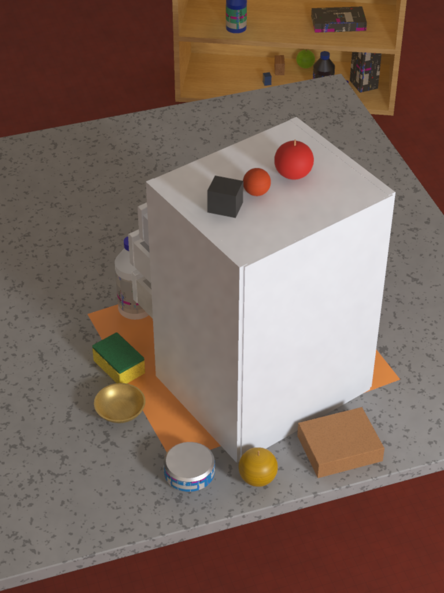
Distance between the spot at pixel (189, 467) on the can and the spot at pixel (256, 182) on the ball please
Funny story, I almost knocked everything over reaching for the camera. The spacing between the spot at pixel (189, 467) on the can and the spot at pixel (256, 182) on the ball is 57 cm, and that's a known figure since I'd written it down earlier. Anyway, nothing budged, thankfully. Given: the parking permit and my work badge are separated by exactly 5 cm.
57 cm
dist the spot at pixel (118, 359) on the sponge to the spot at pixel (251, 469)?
40 cm
